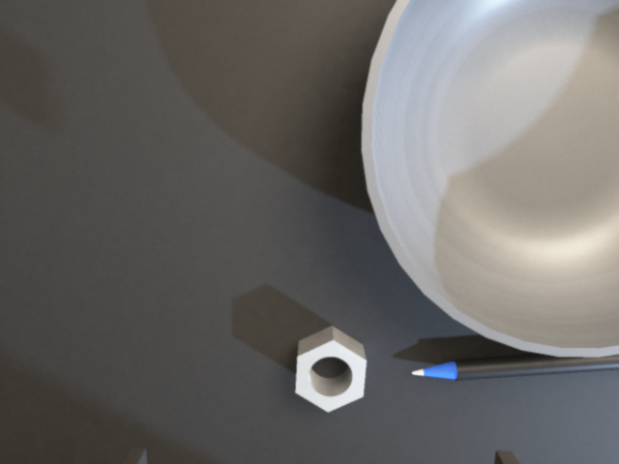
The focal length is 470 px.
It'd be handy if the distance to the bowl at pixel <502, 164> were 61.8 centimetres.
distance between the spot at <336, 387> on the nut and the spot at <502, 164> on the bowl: 10.4 centimetres
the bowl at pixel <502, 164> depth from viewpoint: 16.8 centimetres
